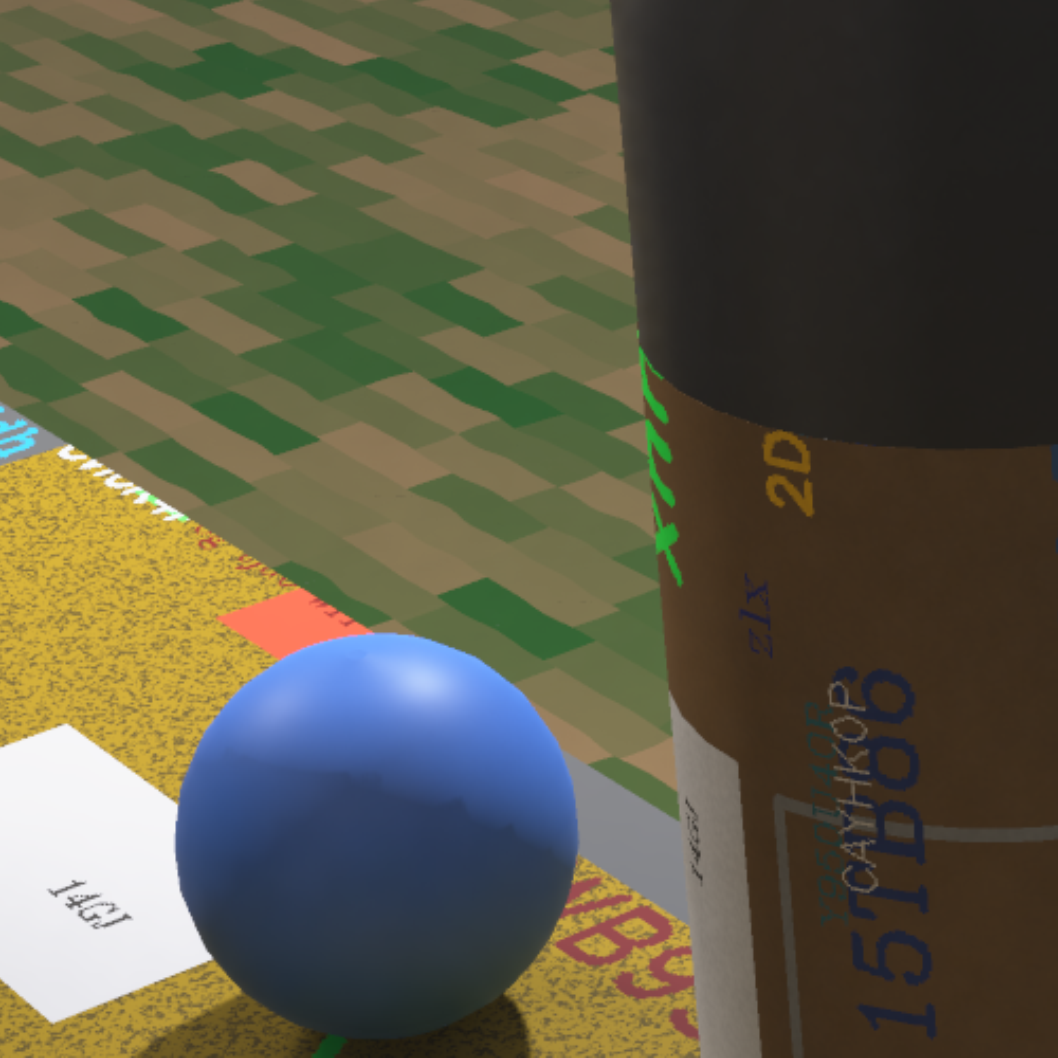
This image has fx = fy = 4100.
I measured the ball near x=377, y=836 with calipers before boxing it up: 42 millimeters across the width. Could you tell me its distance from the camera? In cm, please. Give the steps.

Actual span ≈ 4.2 cm (given)
Edge pixels: (197, 926), (556, 746)
Apparent span = √((556 - 197)² + (926 - 746)²) = 402 px
Distance from the camera = focal length × actual span / apparent span = 4100 × 4.2 / 402 = 42.8 cm
